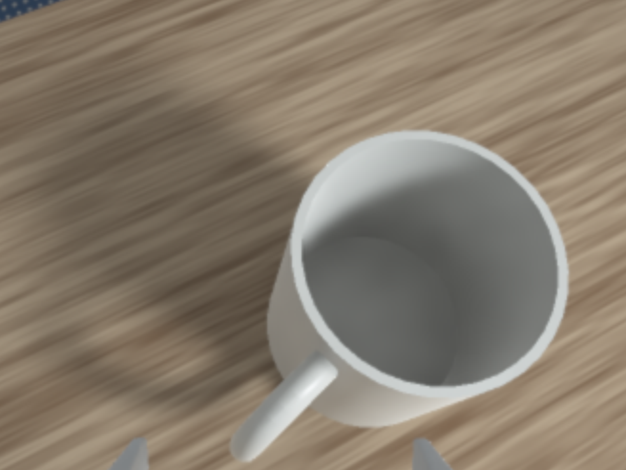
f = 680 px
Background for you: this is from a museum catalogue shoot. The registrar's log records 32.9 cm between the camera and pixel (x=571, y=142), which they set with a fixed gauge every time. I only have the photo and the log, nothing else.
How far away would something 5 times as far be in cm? It works out to 164.5 cm.
